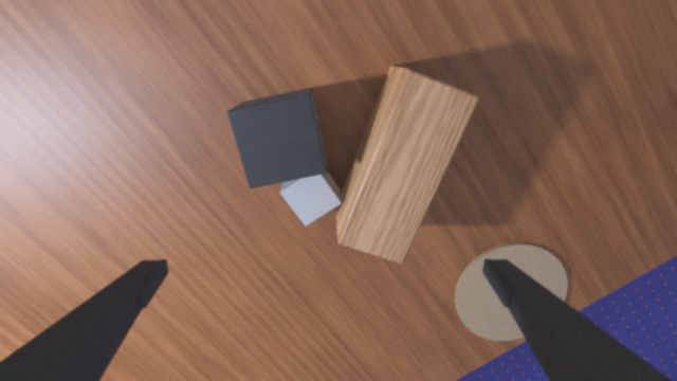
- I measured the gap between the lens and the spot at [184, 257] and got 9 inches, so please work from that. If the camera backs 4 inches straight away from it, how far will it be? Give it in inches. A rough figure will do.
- 13 inches
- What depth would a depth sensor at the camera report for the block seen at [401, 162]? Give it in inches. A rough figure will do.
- Roughly 7 inches
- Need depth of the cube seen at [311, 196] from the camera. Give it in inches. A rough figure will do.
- Roughly 8 inches
